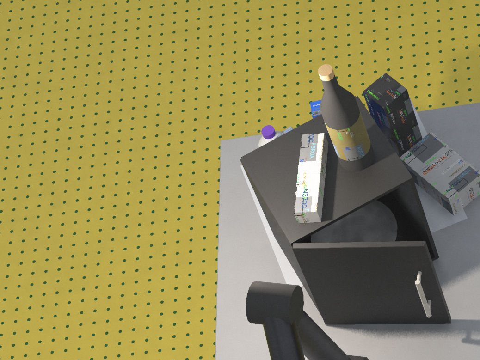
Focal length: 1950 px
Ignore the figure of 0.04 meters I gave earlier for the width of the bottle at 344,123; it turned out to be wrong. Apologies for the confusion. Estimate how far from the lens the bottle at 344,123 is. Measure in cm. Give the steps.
Physical size: about 7.5 cm
Opposite edges: (325, 123), (359, 111)
Apparent size = sqrt((359 - 325)^2 + (123 - 111)^2) = 36 px
Depth = focal length * physical size / apparent size = 1950 * 7.5 / 36 = 406.2 cm
